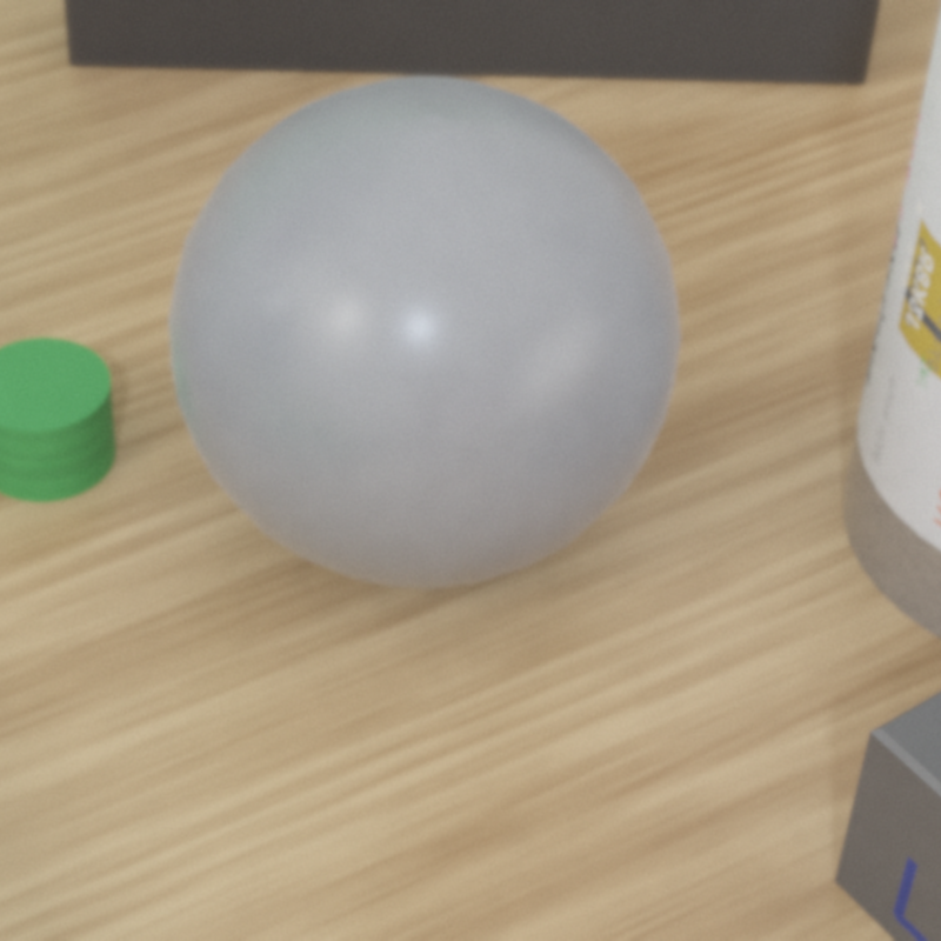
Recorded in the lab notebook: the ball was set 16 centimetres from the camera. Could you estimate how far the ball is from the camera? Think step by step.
Distance from the camera = 16.0 cm (your figure)
So the depth is 16.0 cm.
